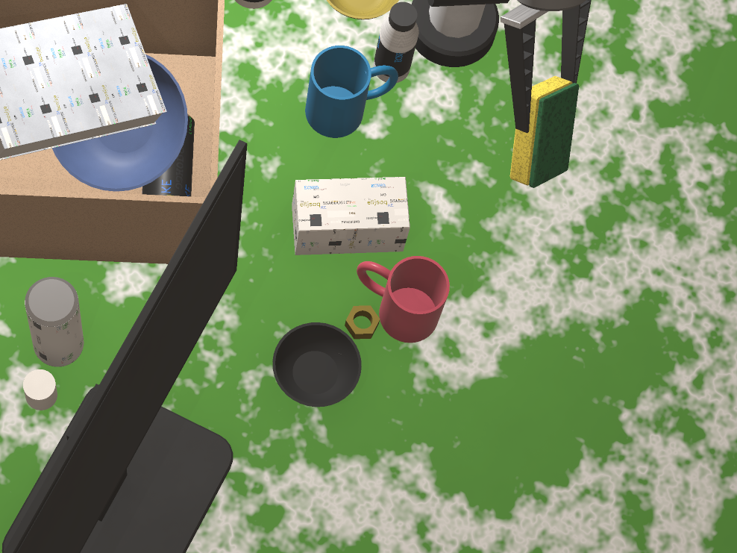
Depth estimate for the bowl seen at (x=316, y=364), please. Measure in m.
2.07 m.
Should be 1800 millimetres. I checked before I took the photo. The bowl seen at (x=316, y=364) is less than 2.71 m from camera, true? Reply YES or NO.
YES.
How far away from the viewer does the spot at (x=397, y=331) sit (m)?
1.8 m.
